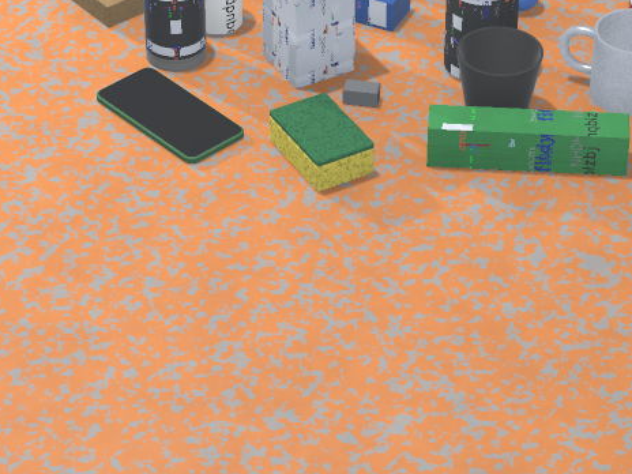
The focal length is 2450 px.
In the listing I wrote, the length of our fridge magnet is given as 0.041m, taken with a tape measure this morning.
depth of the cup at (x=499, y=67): 2.48m
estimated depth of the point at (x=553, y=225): 2.34m
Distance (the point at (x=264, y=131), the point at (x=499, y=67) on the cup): 0.25m
